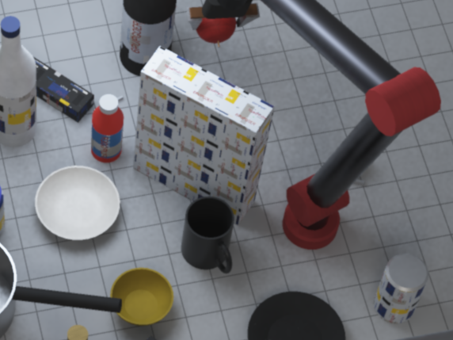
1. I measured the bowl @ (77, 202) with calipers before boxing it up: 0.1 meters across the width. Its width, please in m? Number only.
0.1
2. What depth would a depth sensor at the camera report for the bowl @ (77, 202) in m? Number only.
2.06
